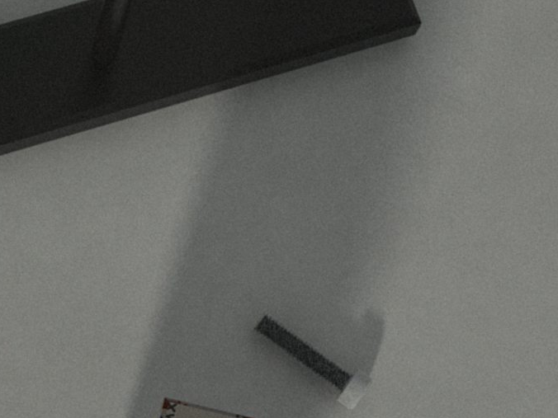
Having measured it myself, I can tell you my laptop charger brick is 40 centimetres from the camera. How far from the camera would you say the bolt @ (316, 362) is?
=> ~57.7 centimetres.
